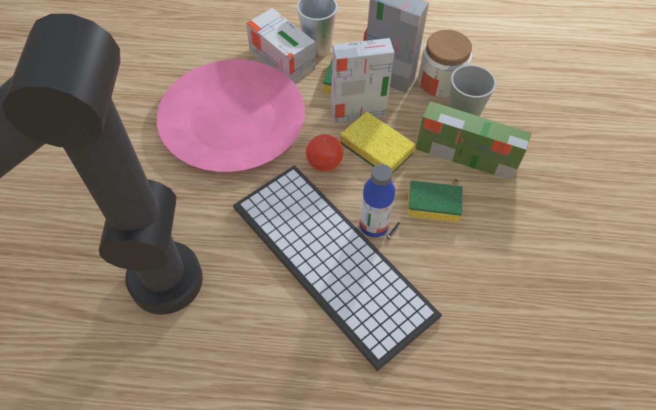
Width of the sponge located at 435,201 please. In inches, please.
approx. 2.4 in
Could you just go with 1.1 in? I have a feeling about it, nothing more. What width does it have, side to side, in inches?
approx. 2.4 in
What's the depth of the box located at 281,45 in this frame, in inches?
approx. 44.3 in
